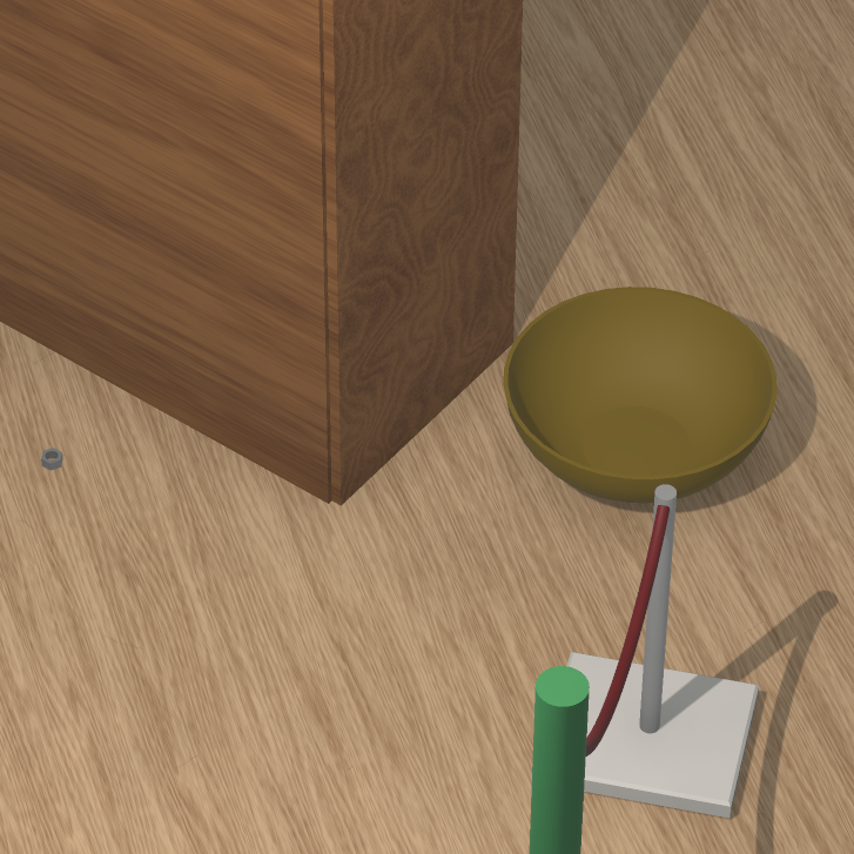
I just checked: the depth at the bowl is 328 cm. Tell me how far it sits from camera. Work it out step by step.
Depth = 328.0 cm (given)
There's nothing to calculate: the depth is 328.0 cm.
